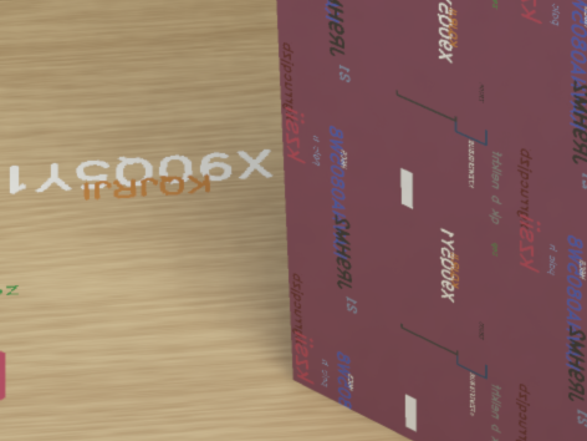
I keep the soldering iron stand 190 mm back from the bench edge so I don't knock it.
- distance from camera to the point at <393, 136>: 1199 mm.
